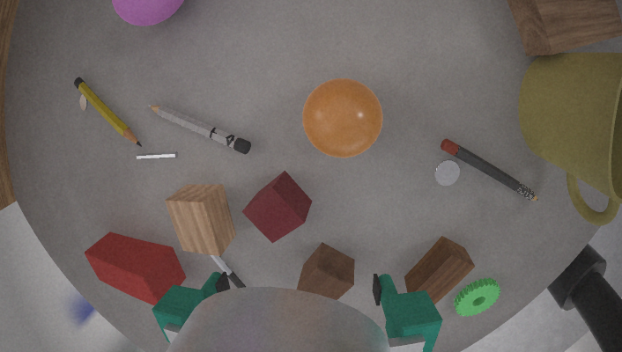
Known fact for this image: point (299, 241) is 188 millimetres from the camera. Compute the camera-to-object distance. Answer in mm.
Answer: 188
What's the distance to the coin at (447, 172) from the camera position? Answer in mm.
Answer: 147
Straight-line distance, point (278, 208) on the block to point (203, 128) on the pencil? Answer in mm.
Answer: 77
